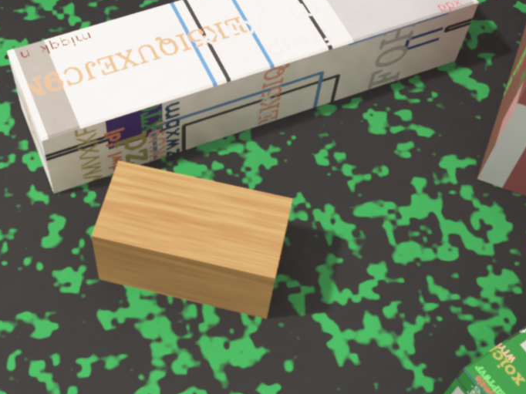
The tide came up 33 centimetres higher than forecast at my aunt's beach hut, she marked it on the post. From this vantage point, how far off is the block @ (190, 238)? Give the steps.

Actual size ≈ 6.2 cm
Edge pixels: (98, 218), (279, 258)
Apparent size = √((279 - 98)² + (258 - 218)²) = 185 px
Focal length ≈ 870 px
Distance = focal length · actual size / apparent size = 870 · 6.2 / 185 = 29.2 cm
